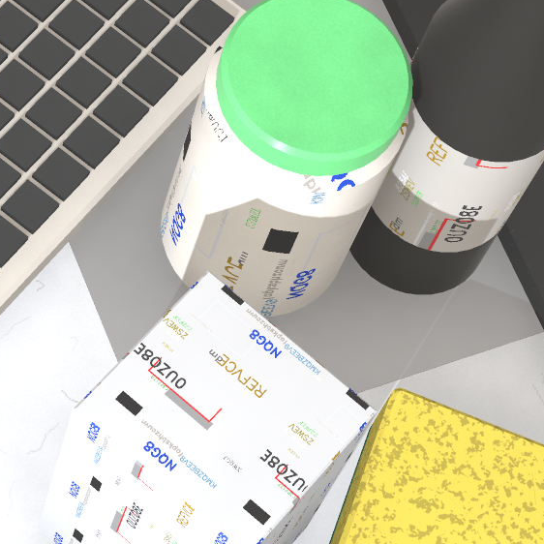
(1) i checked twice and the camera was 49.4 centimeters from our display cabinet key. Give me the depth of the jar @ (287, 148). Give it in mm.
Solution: Relative to the camera, the jar @ (287, 148) sits at a depth of 799 mm.
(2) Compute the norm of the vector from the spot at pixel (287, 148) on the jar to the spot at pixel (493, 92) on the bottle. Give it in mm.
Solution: From the spot at pixel (287, 148) on the jar to the spot at pixel (493, 92) on the bottle it is 73 mm.
